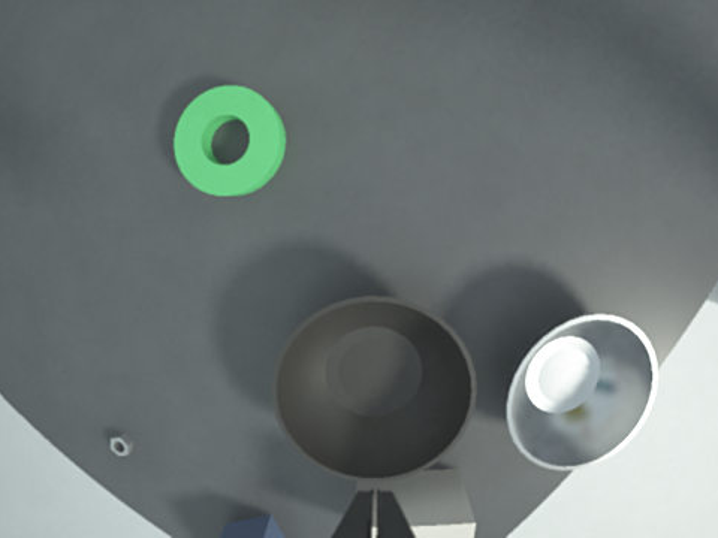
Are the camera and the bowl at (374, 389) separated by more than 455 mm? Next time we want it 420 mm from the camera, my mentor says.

no

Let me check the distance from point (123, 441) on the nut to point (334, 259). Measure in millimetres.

221

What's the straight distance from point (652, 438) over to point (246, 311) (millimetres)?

1128

